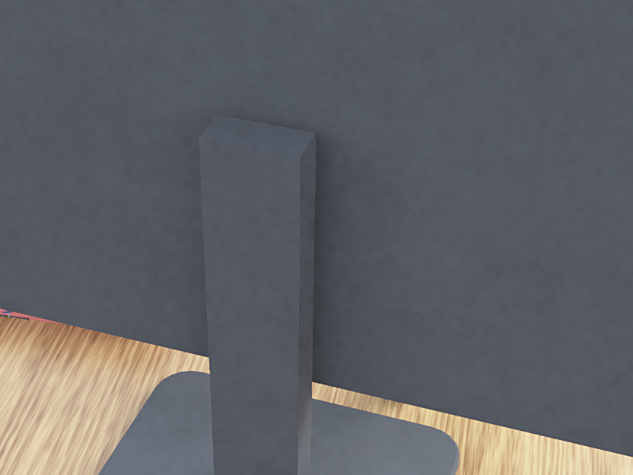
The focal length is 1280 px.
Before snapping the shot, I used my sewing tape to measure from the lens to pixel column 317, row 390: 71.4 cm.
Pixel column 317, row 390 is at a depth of 71.4 cm.
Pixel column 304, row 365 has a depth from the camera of 57.4 cm.
